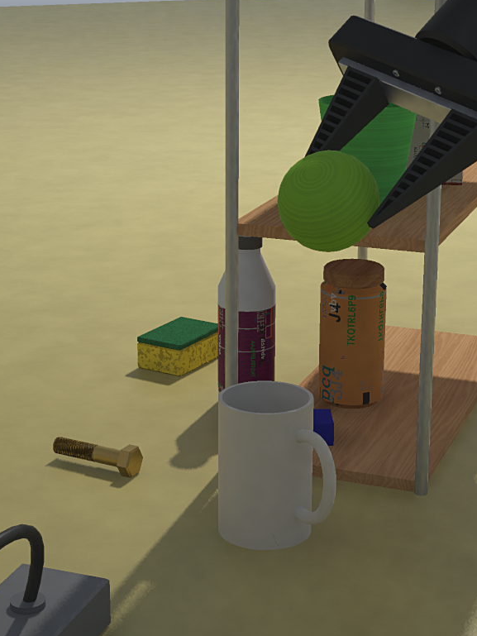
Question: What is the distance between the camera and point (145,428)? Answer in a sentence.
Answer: It's 136.9 cm away.

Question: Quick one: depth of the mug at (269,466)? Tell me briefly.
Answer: Maybe 110.5 cm.

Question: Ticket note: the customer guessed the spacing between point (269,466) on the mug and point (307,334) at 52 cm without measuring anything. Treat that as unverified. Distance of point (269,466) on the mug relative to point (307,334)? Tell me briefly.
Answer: About 55.5 cm apart.

